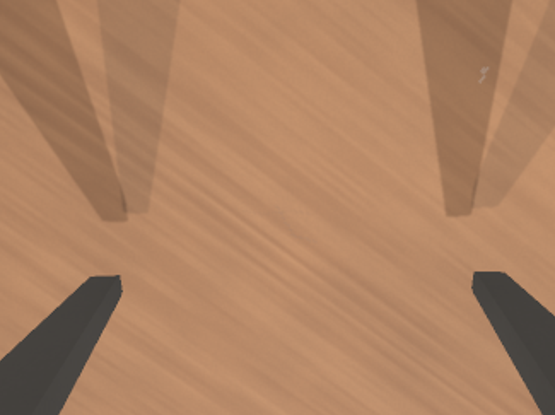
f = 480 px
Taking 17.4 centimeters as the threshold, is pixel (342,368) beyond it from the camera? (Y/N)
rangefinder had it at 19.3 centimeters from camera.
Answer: Y.
